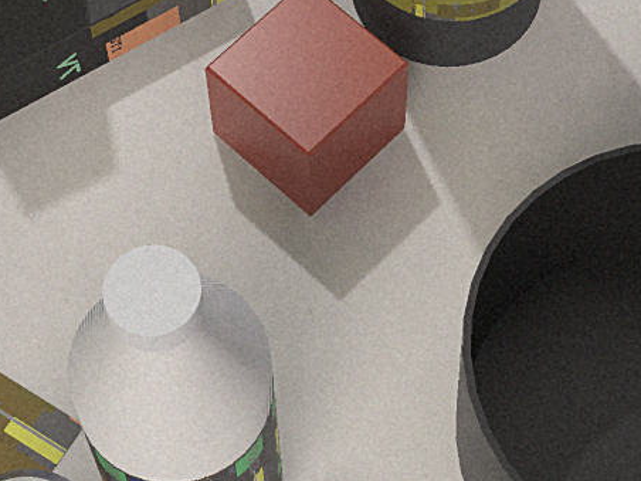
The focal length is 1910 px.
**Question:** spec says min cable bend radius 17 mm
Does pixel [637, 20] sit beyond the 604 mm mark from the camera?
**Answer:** yes

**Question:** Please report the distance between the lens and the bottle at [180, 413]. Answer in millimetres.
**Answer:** 610 mm

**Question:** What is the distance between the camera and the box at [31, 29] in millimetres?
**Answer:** 821 mm

